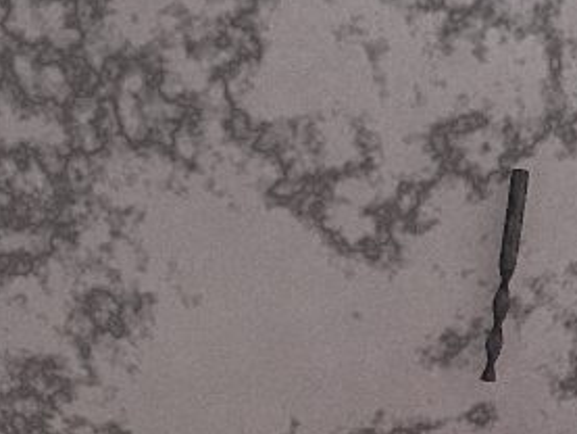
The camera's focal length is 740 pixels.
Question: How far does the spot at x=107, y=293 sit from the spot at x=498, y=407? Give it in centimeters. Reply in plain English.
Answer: Going straight from the spot at x=498, y=407 to the spot at x=107, y=293 covers 10.8 centimeters.

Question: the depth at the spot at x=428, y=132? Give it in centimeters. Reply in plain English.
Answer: The camera sees the spot at x=428, y=132 at a depth of 17.3 centimeters.

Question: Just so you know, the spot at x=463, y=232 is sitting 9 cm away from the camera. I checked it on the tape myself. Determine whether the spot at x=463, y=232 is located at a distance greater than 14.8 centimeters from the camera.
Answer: no

